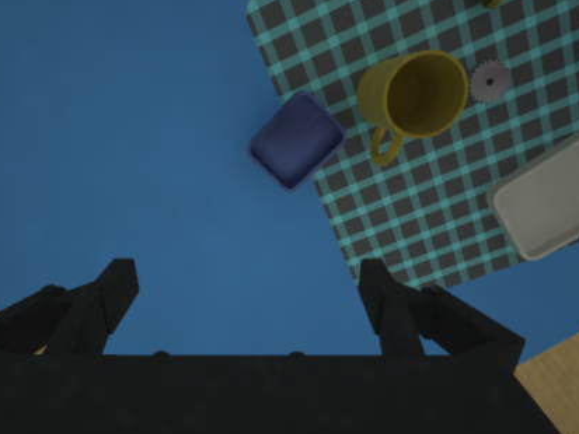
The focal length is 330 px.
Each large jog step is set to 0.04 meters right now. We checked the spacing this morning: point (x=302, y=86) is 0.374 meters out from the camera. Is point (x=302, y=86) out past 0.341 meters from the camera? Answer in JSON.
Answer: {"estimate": true}
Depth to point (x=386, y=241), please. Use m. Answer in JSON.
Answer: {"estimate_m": 0.45}
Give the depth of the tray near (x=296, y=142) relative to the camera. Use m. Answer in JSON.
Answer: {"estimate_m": 0.393}
